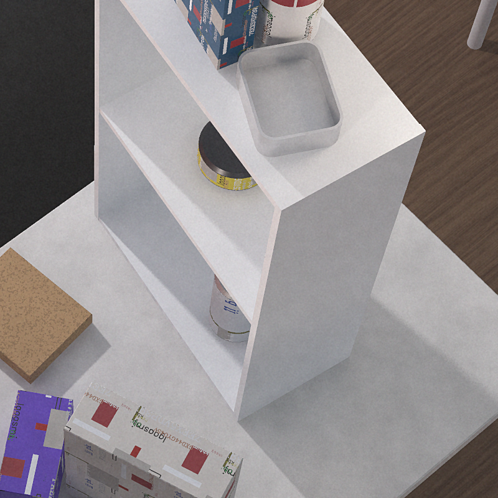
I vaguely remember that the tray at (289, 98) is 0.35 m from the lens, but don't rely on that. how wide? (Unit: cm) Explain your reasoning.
Distance ≈ 157.0 cm
Opposite edges: (245, 111), (333, 84)
Size in the image = √((333 - 245)² + (111 - 84)²) = 92 px
Focal length ≈ 1670 px
Real size = distance · size in the image / focal length = 157.0 · 92 / 1670 = 8.6 cm
